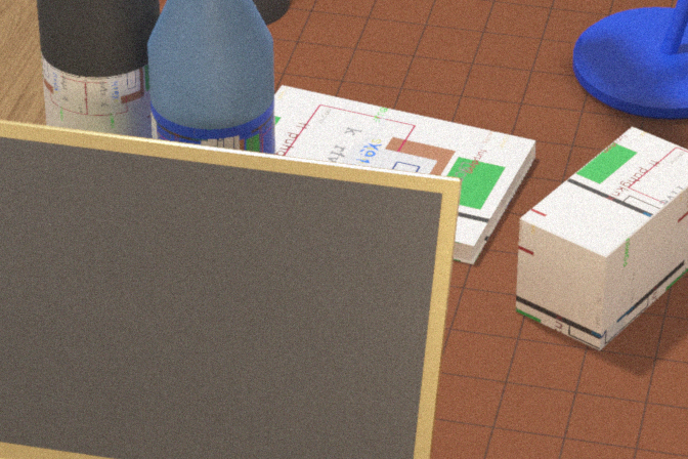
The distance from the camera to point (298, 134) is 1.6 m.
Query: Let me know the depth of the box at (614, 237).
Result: About 1.43 m.
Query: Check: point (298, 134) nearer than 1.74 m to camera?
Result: Yes.
